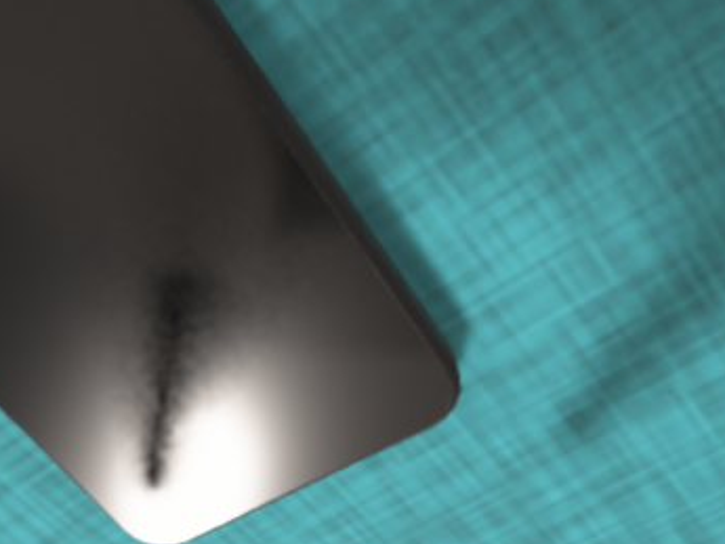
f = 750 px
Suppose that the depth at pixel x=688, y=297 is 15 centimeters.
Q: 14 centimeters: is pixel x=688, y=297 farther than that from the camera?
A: yes
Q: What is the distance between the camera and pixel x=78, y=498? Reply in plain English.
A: Along the camera's viewing axis, pixel x=78, y=498 is 17.3 centimeters out.
